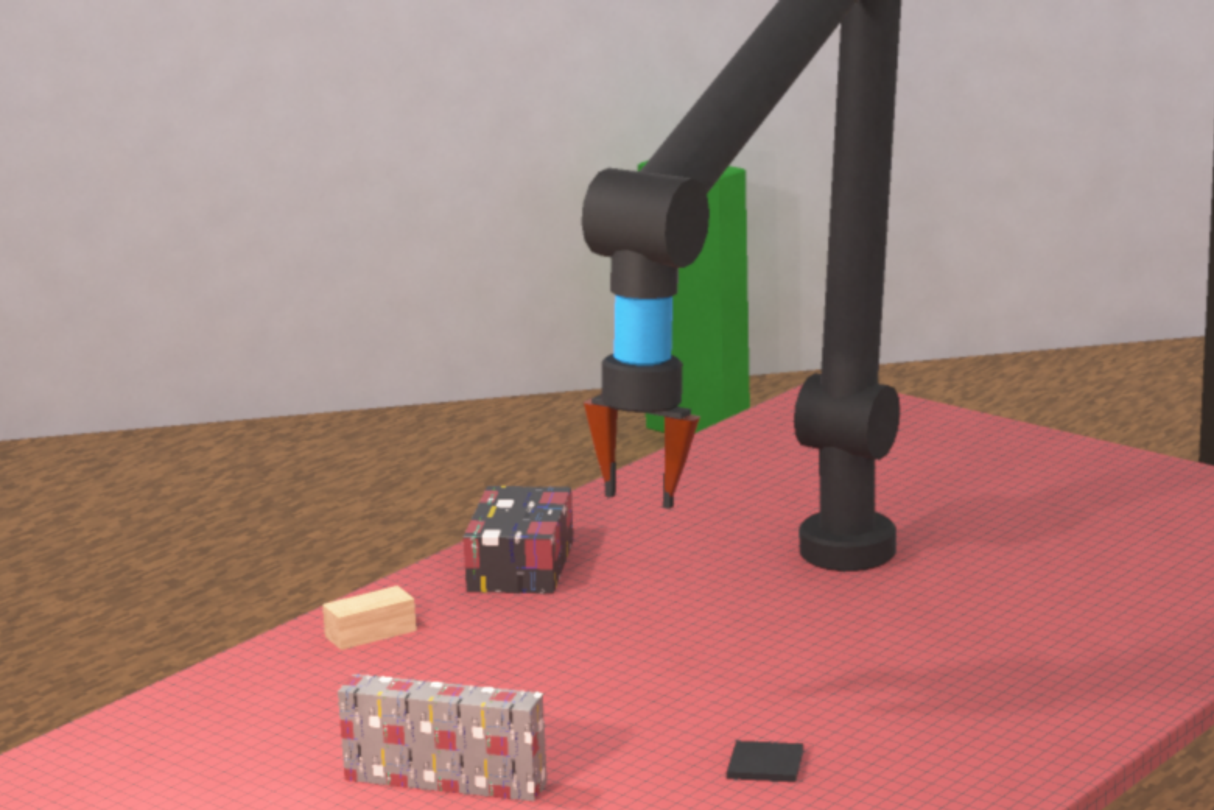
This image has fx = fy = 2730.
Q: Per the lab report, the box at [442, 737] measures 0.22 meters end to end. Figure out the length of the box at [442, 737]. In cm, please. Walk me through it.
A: Real size = 22.0 cm (as stated)
There's nothing to calculate: the length is 22.0 cm.
